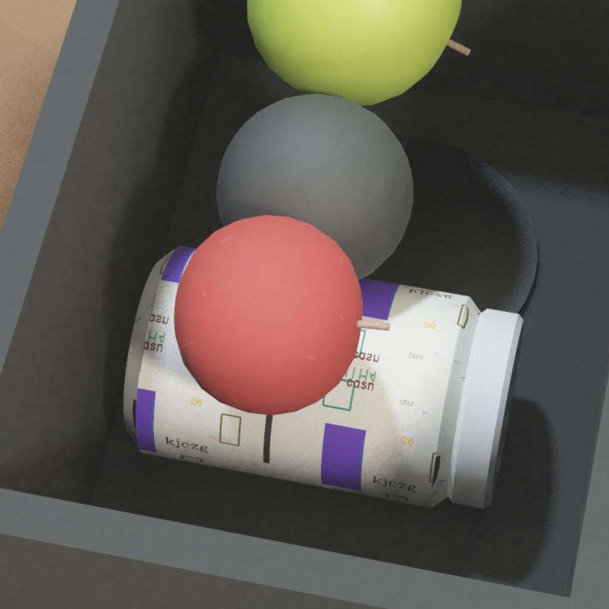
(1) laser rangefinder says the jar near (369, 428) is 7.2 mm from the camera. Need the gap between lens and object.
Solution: I think there's been a mix-up: it looks like 786 mm, not 7.2 mm.
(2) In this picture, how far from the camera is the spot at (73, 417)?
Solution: I'd say 788 mm.
